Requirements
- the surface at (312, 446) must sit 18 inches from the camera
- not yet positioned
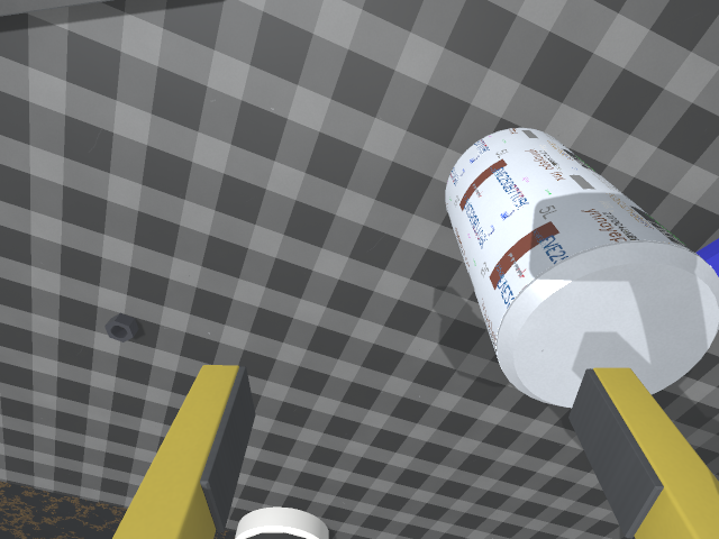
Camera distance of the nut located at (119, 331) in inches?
The camera is 11.4 inches from the nut located at (119, 331).
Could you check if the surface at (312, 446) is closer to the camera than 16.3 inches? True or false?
True.
